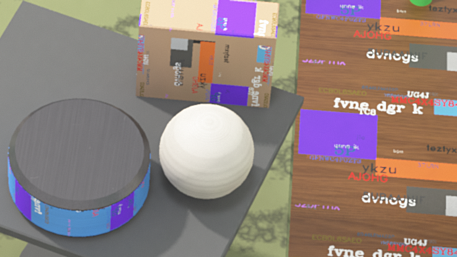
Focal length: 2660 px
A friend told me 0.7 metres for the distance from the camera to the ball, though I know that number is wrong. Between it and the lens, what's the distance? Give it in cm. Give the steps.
Physical span ≈ 5.6 cm
Opposite edges: (168, 179), (243, 123)
Span in the image = √((243 - 168)² + (179 - 123)²) = 94 px
Depth = focal length × physical span / span in the image = 2660 × 5.6 / 94 = 158.5 cm
